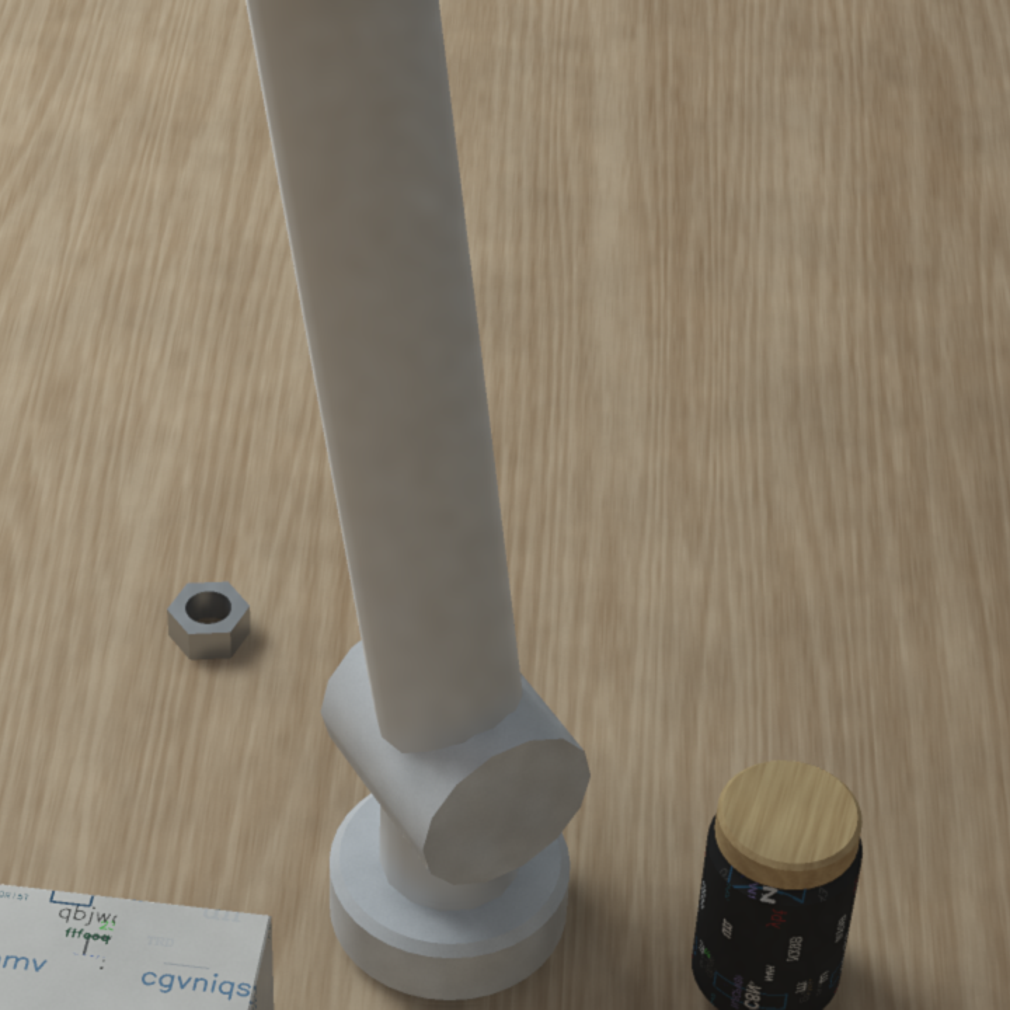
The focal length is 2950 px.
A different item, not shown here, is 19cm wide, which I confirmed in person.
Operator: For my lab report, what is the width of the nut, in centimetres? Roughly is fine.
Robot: Approximately 4cm
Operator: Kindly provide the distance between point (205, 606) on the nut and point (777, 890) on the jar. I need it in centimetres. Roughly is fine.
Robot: Approximately 33cm
